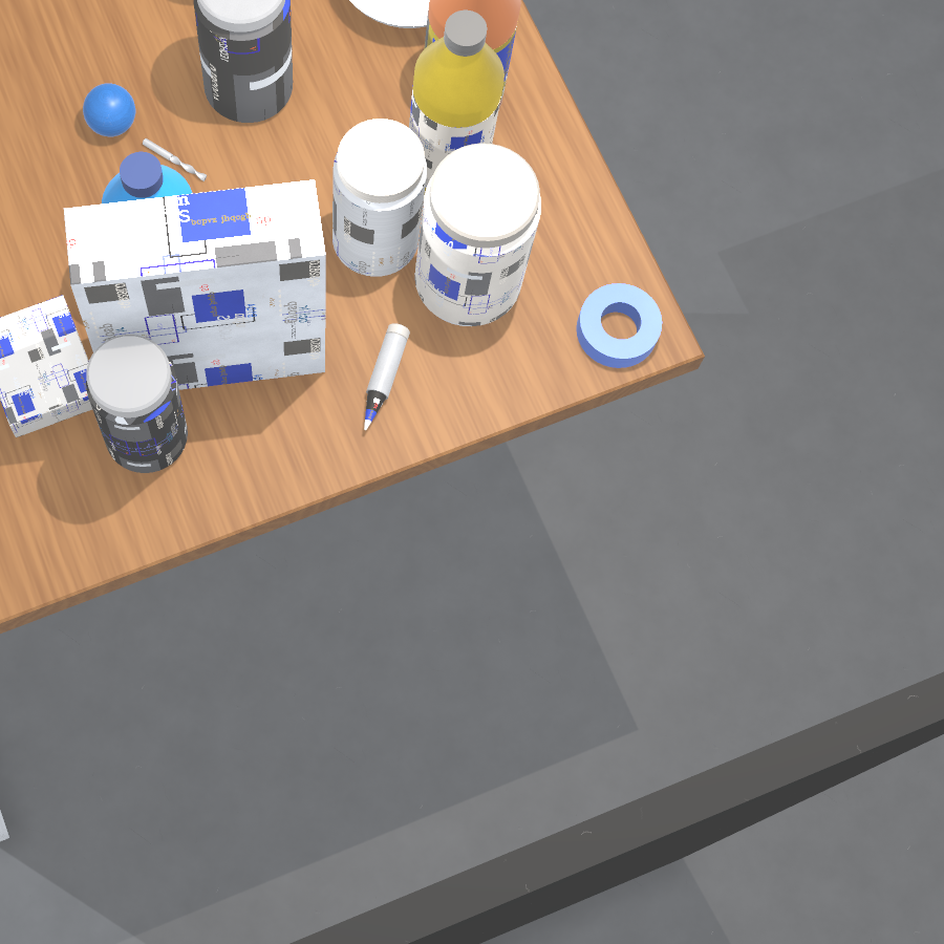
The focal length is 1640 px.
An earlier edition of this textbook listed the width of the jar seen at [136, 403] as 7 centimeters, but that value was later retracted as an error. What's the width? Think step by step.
Depth ≈ 116.0 cm
Edges: (94, 414), (179, 393)
Span in the image = √((179 - 94)² + (414 - 393)²) = 88 px
Physical span = depth · span in the image / focal length = 116.0 · 88 / 1640 = 6.2 cm
